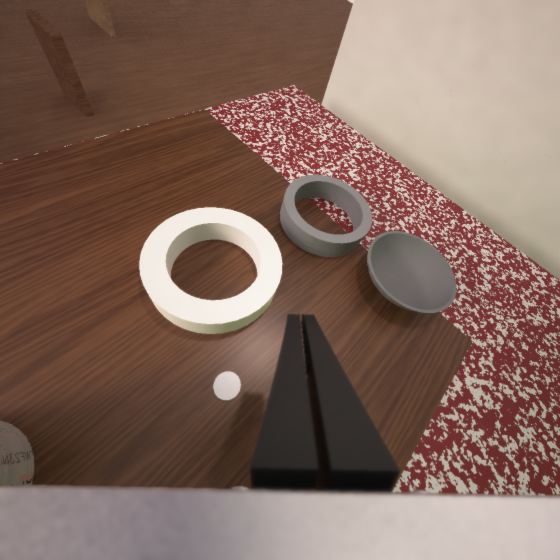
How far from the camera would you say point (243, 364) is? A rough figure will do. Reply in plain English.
I'd say 20 centimeters.

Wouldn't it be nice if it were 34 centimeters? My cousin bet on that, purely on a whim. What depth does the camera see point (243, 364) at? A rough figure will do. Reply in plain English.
Maybe 20 centimeters.

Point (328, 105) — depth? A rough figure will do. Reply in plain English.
About 54 centimeters.

